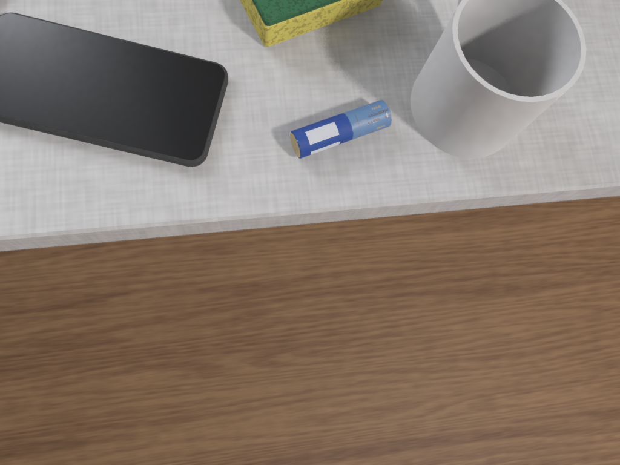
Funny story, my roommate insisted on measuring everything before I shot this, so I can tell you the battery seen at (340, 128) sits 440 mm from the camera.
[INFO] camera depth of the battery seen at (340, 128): 440 mm
